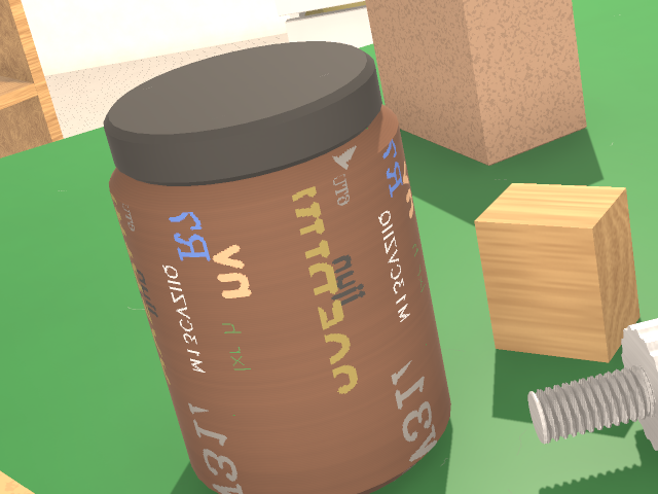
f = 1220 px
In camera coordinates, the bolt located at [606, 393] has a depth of 13.6 inches.
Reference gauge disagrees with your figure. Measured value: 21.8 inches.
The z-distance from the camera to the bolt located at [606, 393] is 21.8 inches.
